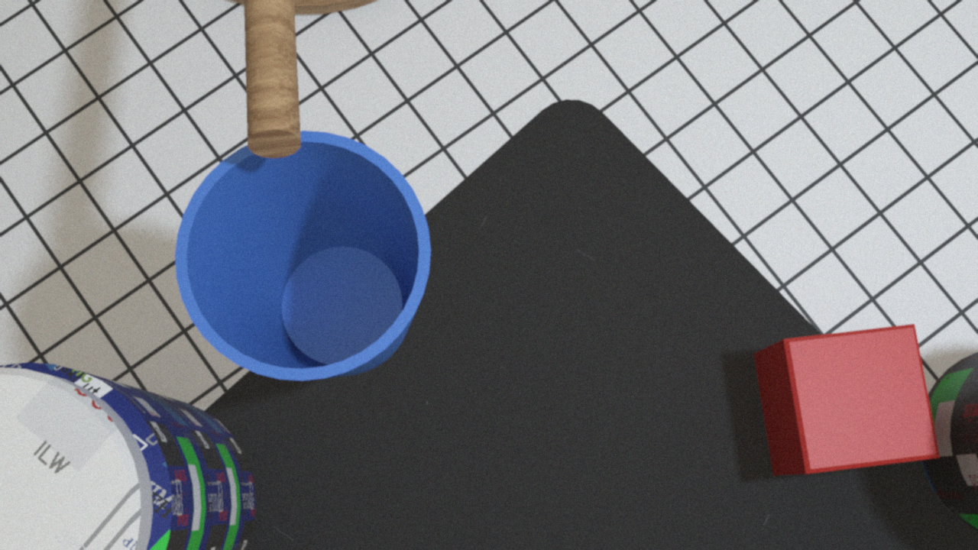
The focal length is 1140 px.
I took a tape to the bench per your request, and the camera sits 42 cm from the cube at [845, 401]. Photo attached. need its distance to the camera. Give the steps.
Depth: about 42.0 cm, as given
So the depth is 42.0 cm.
